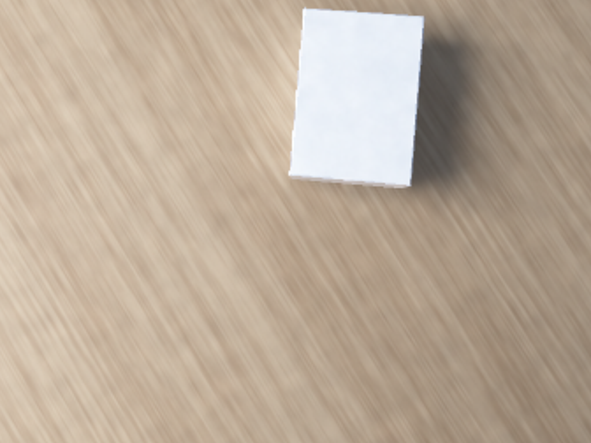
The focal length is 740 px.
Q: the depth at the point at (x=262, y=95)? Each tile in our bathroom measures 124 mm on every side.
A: about 209 mm
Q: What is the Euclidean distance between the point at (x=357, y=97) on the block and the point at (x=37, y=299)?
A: about 108 mm
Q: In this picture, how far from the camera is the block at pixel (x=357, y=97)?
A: about 188 mm
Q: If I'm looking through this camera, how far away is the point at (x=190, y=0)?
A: about 210 mm
